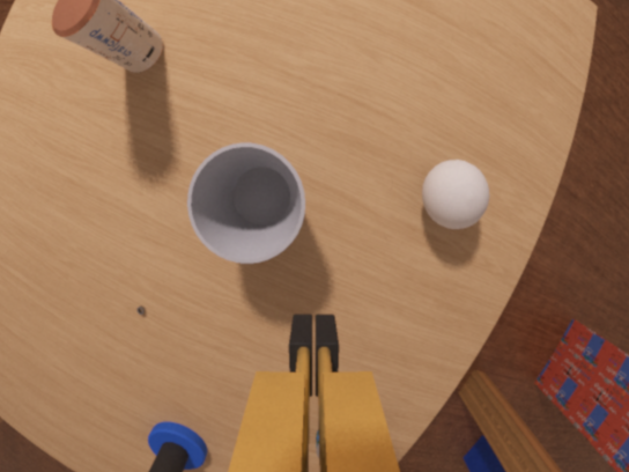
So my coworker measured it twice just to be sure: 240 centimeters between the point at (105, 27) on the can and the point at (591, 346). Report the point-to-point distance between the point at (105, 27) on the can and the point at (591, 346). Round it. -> 240 centimeters.
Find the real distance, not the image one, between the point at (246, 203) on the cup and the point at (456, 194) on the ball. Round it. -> About 24 centimeters.
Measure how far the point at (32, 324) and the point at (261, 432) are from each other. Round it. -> About 63 centimeters.
